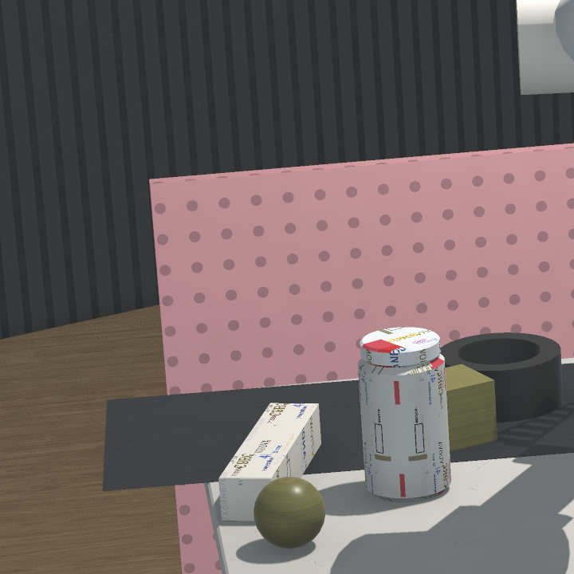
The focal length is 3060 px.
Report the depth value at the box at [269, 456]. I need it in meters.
2.52 metres
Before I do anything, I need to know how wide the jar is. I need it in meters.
0.07 metres
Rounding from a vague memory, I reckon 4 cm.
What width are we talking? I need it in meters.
0.07 metres
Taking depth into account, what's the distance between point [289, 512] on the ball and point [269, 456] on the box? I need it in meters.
0.14 metres
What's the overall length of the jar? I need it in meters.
0.14 metres
